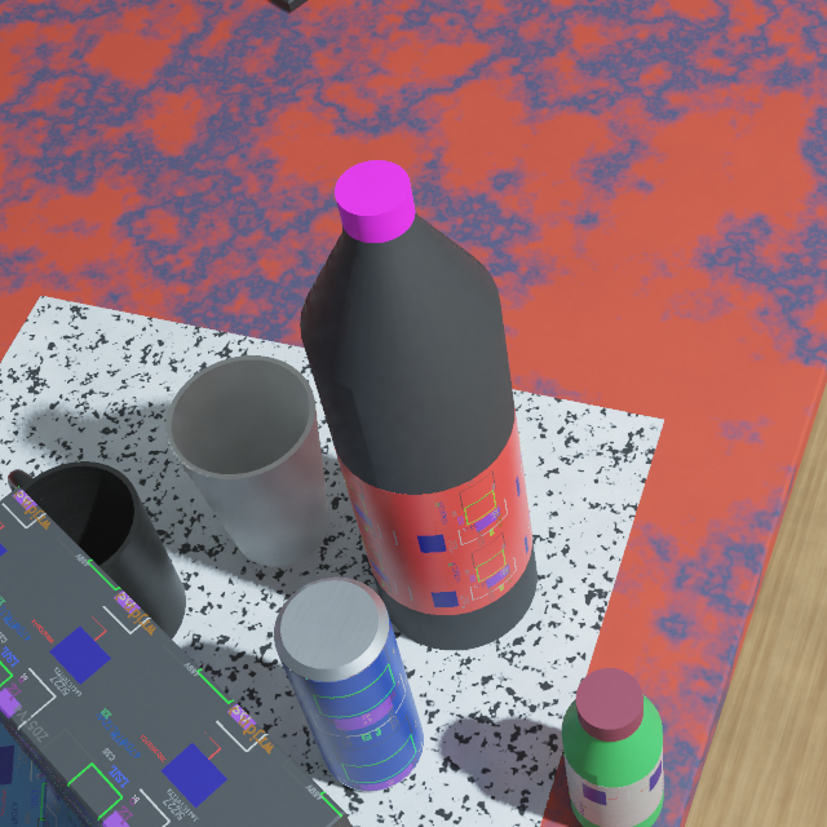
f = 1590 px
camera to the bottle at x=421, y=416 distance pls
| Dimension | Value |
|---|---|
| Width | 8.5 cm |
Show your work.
True size: about 8.5 cm (your figure)
Edge pixels: (329, 432), (510, 378)
Size in pixels = sqrt((510 - 329)^2 + (432 - 378)^2) = 189 px
Depth = focal length * true size / size in pixels = 1590 * 8.5 / 189 = 71.5 cm
